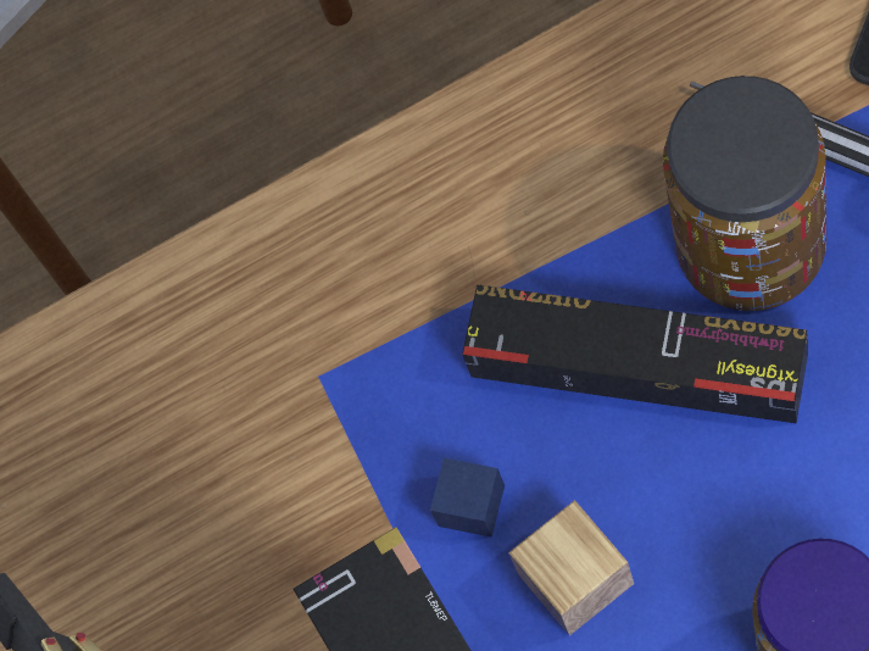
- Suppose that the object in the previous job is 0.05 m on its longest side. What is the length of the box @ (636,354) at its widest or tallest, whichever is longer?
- close to 0.19 m
